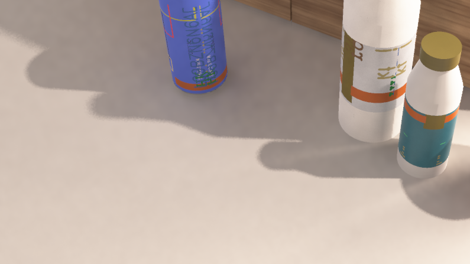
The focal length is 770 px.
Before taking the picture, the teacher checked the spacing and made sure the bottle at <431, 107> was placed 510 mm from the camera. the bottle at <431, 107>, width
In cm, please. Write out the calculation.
Distance = 51.0 cm (given)
Opposite edges: (404, 101), (458, 108)
Span in the image = sqrt((458 - 404)^2 + (108 - 101)^2) = 54 px
Physical span = distance * span in the image / focal length = 51.0 * 54 / 770 = 3.6 cm
